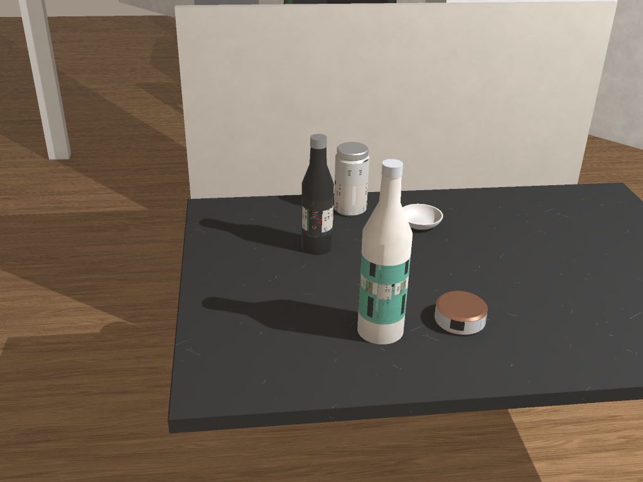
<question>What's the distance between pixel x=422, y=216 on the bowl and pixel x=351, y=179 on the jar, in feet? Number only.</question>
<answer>0.6</answer>
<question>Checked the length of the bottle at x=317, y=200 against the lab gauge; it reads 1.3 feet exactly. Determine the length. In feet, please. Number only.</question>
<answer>1.3</answer>
